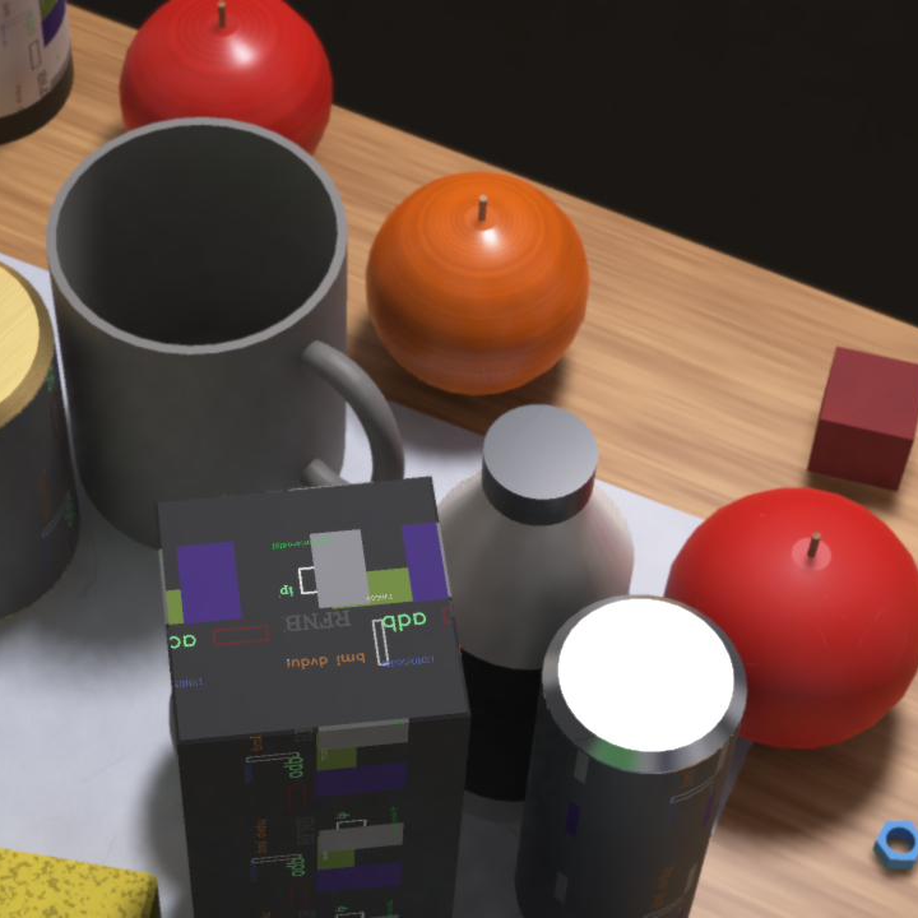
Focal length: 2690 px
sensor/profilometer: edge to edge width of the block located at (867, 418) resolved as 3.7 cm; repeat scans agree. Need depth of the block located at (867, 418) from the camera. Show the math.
Real span ≈ 3.7 cm, as given
Edges: (820, 408), (916, 429)
Apparent span = √((916 − 820)² + (429 − 408)²) = 98 px
Depth = focal length × real span ÷ apparent span = 2690 × 3.7 ÷ 98 = 101.6 cm
